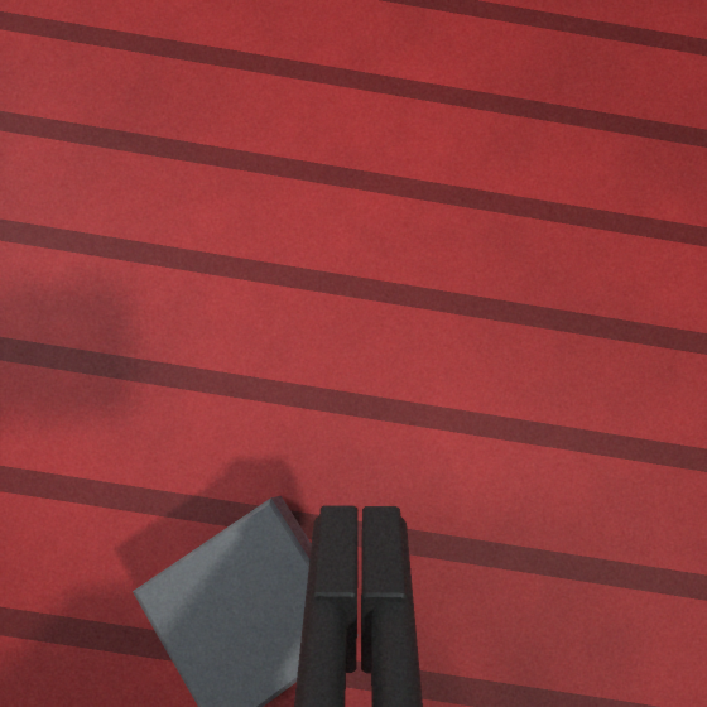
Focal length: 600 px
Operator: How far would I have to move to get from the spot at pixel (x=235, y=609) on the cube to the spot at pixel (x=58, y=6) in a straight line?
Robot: I get 226 millimetres.
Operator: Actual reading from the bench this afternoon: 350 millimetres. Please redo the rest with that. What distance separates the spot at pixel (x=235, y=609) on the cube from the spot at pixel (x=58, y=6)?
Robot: I get 350 millimetres.
